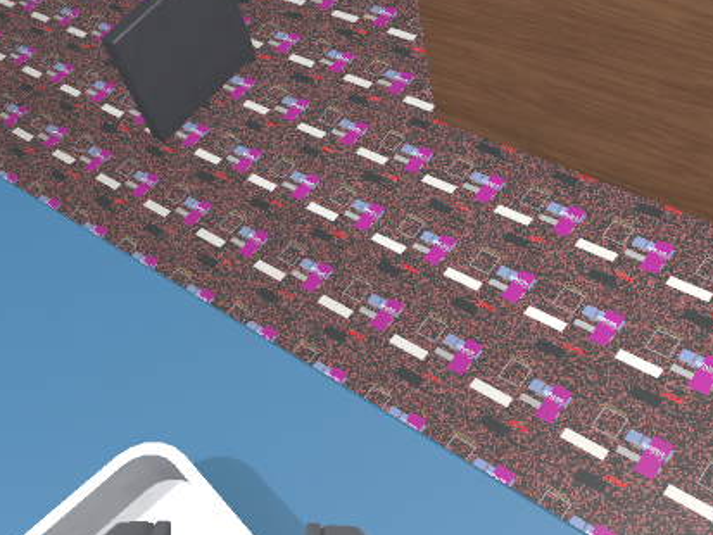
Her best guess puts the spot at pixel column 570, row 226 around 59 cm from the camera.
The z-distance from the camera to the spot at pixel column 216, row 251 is 171.4 cm.
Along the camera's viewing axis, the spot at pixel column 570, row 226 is 158.1 cm out.
